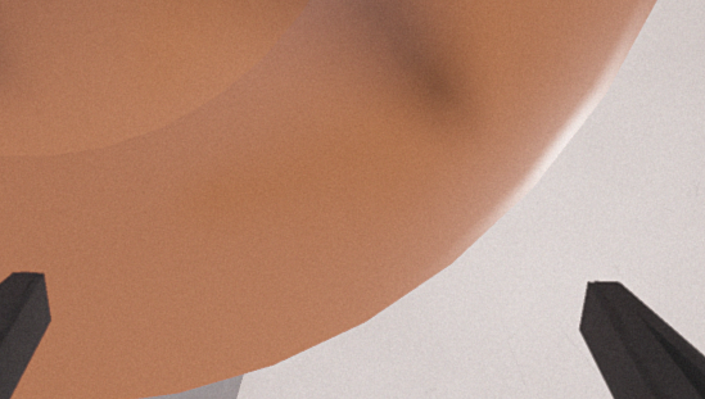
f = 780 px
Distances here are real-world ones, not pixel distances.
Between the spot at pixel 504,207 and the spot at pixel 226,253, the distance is 0.049 m.
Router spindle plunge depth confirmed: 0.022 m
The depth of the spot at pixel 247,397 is 0.17 m.
